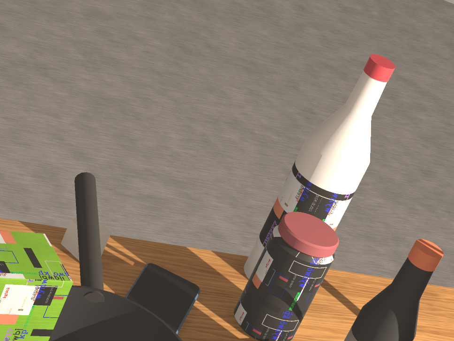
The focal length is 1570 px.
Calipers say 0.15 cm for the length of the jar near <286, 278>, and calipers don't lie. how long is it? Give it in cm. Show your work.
0.15 cm can't be right, so I'll go by the picture.
Depth ~ 170.7 cm
Endpoints: (256, 339), (316, 218)
Span in the image = sqrt((316 - 256)**2 + (339 - 218)**2) = 135 px
Real span = depth * span in the image / focal length = 170.7 * 135 / 1570 = 14.7 cm
